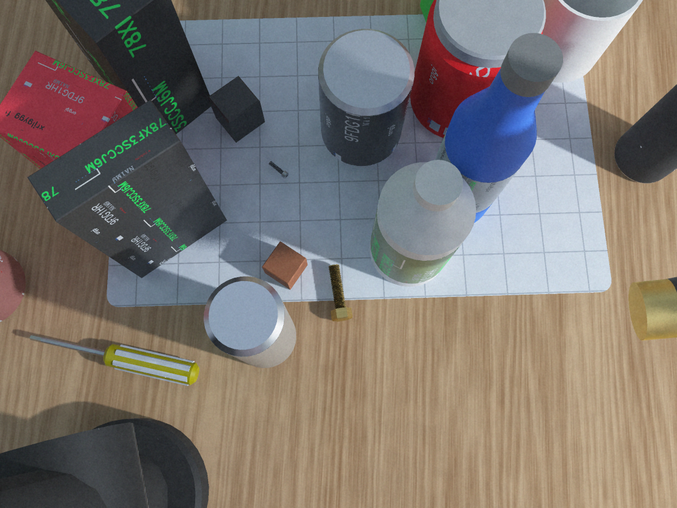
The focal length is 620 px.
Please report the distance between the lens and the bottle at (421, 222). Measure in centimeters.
About 41.1 centimeters
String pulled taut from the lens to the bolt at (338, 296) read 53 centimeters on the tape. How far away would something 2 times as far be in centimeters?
106 centimeters
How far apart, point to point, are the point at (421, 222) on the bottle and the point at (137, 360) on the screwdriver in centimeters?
About 26.3 centimeters
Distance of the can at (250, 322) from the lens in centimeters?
About 40.2 centimeters
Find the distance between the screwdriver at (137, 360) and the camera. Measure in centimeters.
About 50.8 centimeters
